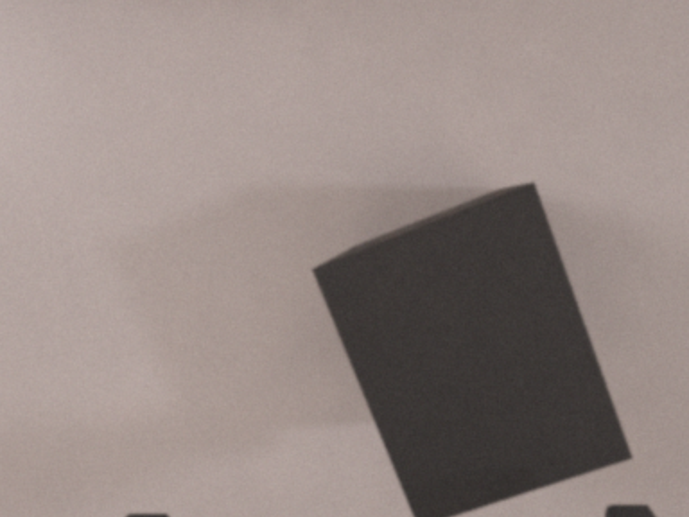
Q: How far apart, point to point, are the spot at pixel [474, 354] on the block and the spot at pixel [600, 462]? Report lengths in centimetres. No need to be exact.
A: ~4 centimeters.
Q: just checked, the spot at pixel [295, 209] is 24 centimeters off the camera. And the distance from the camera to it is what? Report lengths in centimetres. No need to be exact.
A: 24 centimeters.
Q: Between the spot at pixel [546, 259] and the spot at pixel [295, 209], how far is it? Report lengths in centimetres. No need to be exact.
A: ~12 centimeters.
